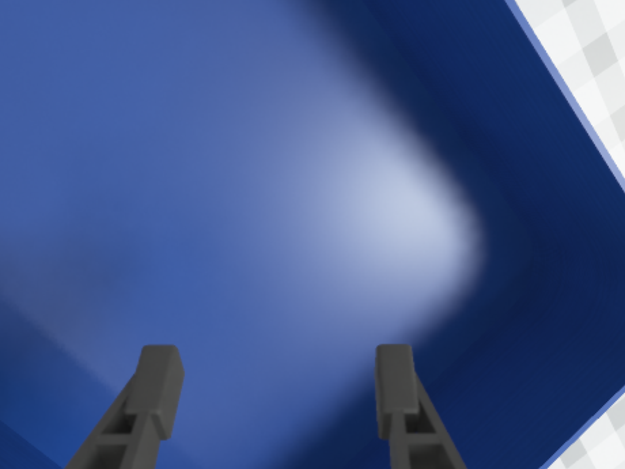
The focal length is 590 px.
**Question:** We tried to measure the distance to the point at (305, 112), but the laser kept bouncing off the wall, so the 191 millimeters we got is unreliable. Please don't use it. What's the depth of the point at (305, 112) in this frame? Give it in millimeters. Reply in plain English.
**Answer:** 199 millimeters from the camera.

